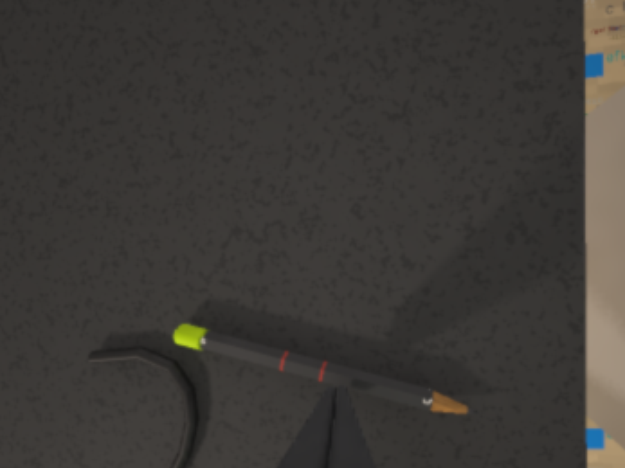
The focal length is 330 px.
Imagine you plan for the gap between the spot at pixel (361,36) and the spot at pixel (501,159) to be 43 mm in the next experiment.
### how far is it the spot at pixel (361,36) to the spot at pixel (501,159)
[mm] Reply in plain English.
The segment joining the spot at pixel (361,36) and the spot at pixel (501,159) has a length of 72 mm.

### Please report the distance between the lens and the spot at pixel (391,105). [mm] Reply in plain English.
The distance from the camera to the spot at pixel (391,105) is 130 mm.

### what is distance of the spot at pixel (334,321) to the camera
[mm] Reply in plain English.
The distance between the lens and the spot at pixel (334,321) is 131 mm.

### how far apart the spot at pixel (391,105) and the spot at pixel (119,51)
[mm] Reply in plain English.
The straight-line distance between the spot at pixel (391,105) and the spot at pixel (119,51) is 121 mm.

